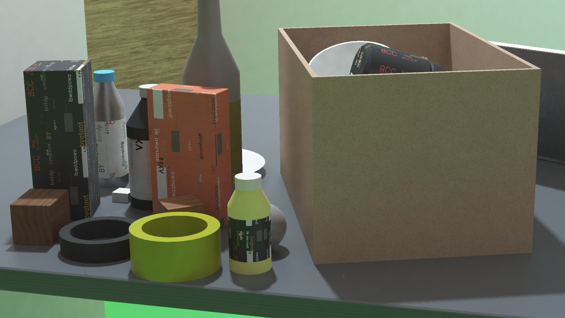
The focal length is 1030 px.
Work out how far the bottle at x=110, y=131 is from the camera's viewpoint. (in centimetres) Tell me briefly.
It's about 147.9 centimeters away.

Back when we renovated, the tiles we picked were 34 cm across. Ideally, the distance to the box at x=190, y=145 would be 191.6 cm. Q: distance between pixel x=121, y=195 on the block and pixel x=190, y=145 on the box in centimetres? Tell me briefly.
Estimated: 18.1 centimeters.

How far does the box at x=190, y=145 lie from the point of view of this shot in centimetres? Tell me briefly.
The camera is 130.2 centimeters from the box at x=190, y=145.

